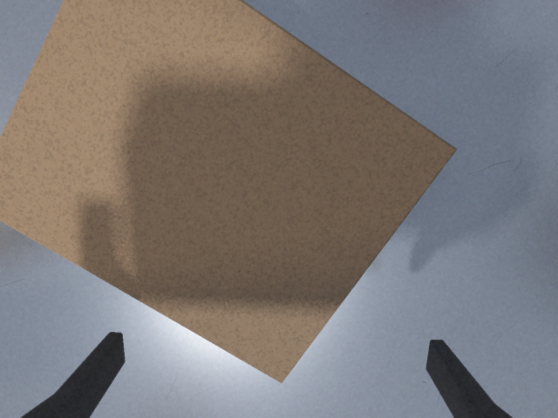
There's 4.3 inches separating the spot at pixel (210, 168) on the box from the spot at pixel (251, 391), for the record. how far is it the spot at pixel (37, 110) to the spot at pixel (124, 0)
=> 1.5 inches
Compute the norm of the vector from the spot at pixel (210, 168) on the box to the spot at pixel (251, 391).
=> 4.3 inches
